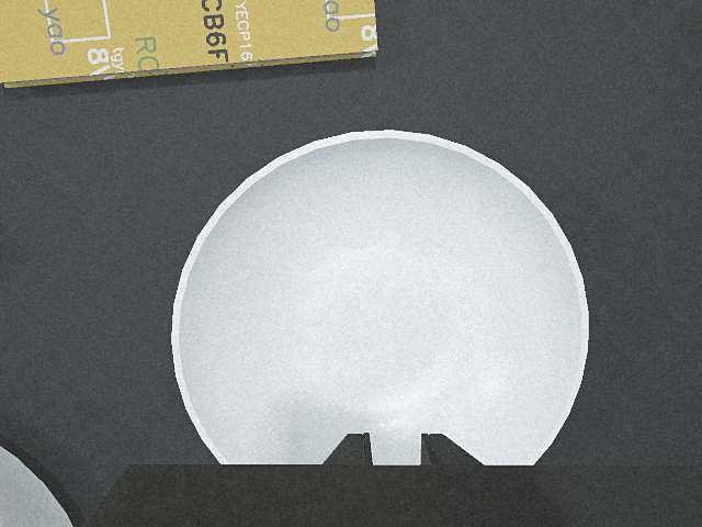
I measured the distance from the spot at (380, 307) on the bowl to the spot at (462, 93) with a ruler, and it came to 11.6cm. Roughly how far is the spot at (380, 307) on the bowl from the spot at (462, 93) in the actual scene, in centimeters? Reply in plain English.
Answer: It's 11.6cm.
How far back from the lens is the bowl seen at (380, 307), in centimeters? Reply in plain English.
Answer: The camera is 28.9cm from the bowl seen at (380, 307).
